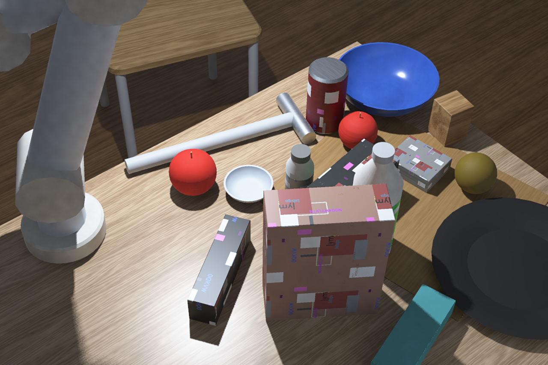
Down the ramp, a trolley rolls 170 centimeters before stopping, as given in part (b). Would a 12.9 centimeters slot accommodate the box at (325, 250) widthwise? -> No.
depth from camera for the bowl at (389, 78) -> 152 centimeters.
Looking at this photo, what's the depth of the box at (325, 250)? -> 105.9 centimeters.
